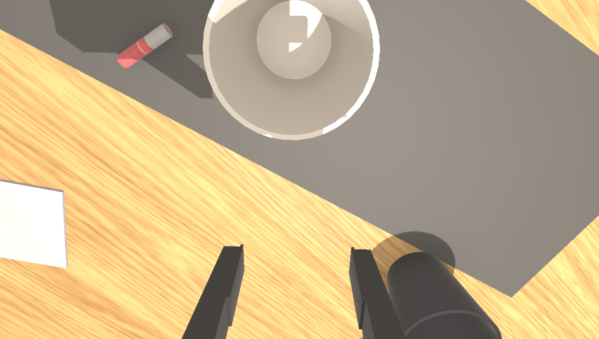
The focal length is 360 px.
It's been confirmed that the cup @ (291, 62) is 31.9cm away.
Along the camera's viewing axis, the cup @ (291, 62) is 31.9cm out.
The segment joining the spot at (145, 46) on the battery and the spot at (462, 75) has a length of 27.9cm.
